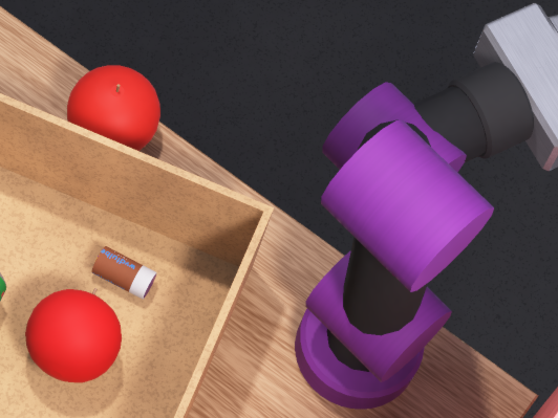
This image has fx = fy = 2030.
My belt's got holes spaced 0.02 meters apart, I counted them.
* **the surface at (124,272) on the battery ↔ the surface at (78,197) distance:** 0.09 meters.
